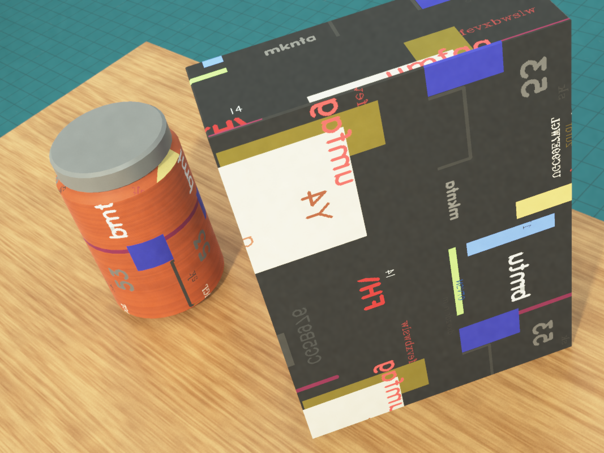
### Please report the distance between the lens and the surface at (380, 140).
about 379 mm

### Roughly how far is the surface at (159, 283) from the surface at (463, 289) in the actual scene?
about 207 mm

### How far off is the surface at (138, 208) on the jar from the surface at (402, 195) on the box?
about 189 mm

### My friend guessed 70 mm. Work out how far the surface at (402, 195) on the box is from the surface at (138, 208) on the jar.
about 189 mm

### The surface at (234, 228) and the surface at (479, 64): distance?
about 312 mm

